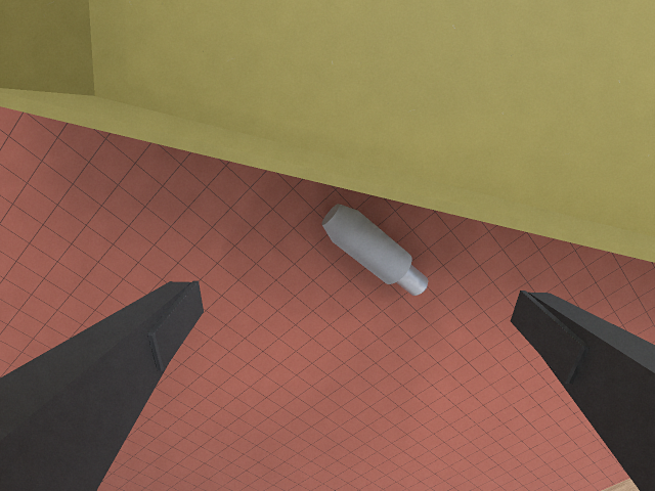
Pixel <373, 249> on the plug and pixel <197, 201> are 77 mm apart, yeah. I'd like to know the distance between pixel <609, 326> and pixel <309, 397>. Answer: roughly 146 mm
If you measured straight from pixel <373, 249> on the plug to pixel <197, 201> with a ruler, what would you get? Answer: 77 mm
